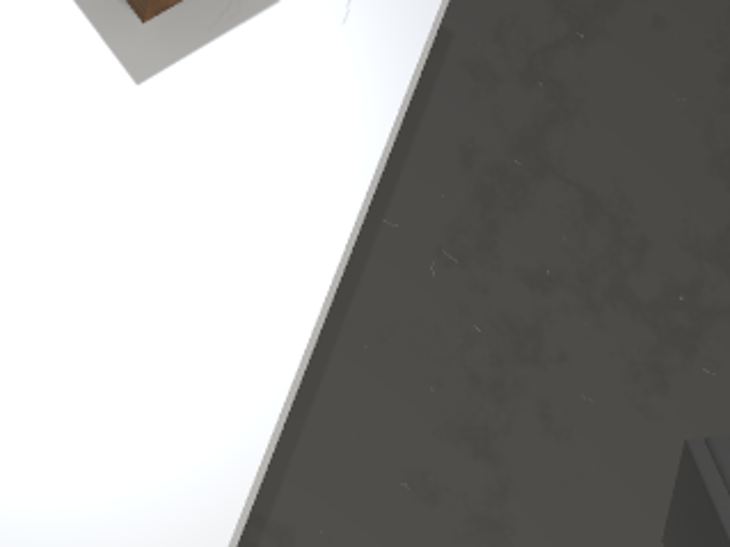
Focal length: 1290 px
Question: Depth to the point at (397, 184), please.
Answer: It's roughly 990 mm from the lens.

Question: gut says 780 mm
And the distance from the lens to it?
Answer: 990 mm from the camera.

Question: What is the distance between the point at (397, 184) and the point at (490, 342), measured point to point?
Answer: About 138 mm apart.

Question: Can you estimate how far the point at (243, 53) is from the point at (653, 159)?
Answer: roughly 808 mm

